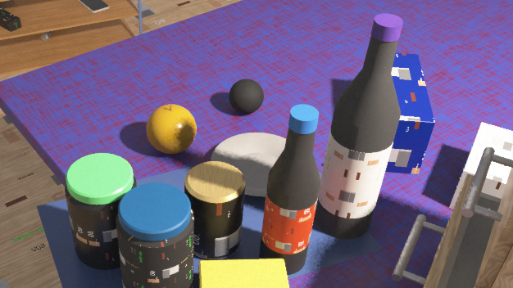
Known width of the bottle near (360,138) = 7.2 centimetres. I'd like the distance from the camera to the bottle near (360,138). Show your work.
True size = 7.2 cm (your figure)
Endpoints: (333, 117), (394, 134)
Size in the image = √((394 - 333)² + (134 - 117)²) = 63 px
Focal length ≈ 640 px
Distance from the camera = focal length × true size / size in the image = 640 × 7.2 / 63 = 73.1 cm
